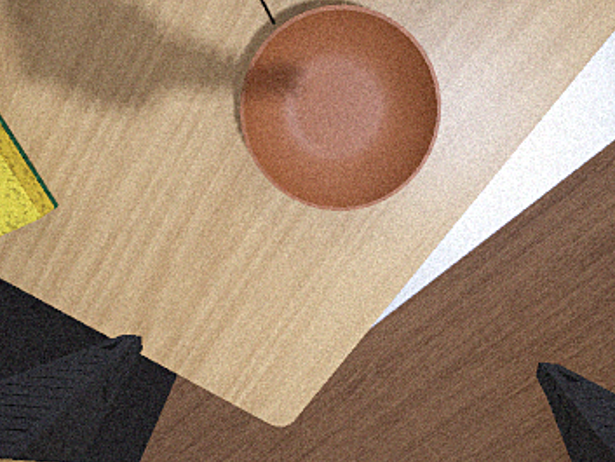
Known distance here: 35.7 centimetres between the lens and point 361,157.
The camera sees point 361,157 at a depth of 35.7 centimetres.
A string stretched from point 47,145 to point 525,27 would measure 31 centimetres.
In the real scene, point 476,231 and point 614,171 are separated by 71.5 centimetres, point to point.
